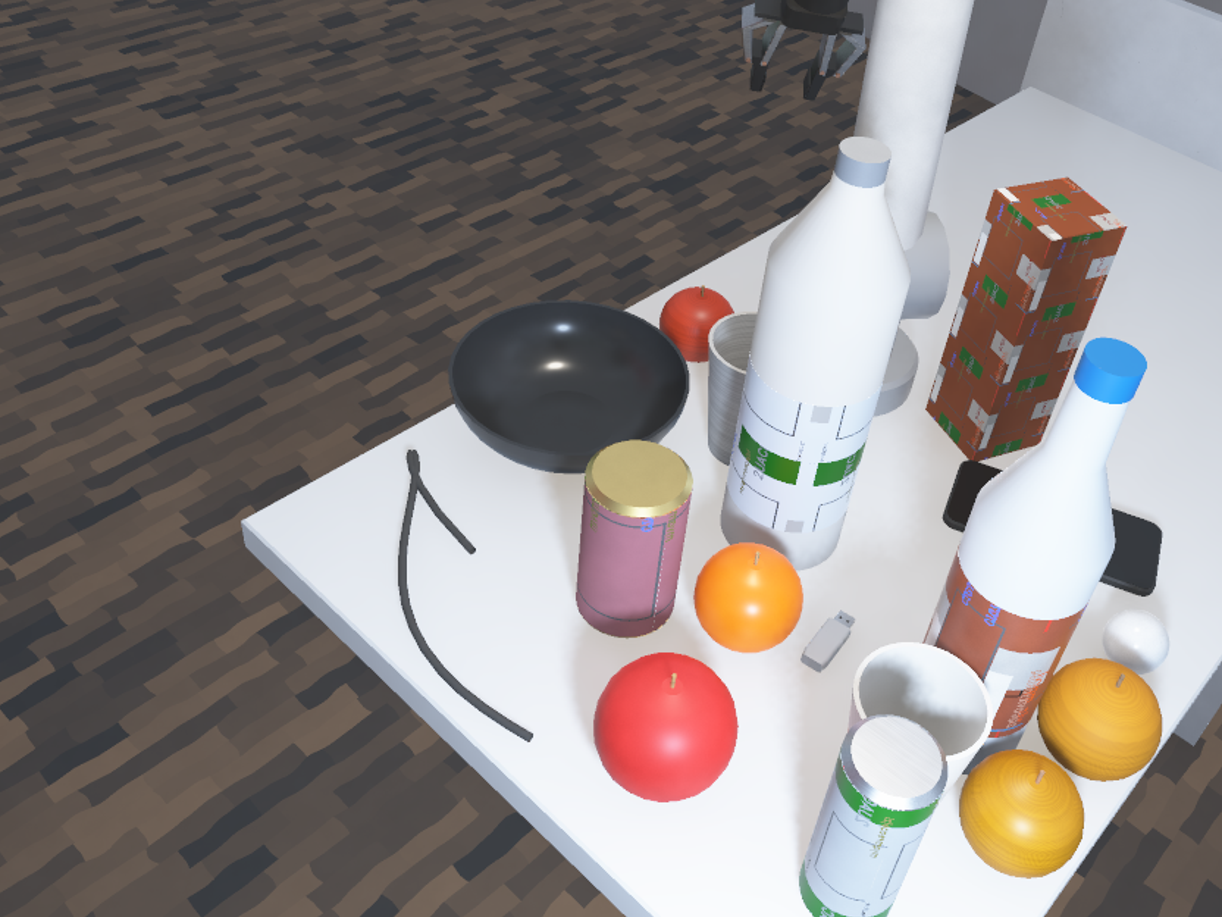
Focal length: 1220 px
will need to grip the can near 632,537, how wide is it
It measures about 0.063 m.
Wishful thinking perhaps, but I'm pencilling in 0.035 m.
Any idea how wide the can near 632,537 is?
Approximately 0.063 m.
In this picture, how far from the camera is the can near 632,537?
The can near 632,537 sits about 0.729 m away.
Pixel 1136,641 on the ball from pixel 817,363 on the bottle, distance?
Around 0.287 m.
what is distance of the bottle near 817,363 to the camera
It's about 0.736 m away.
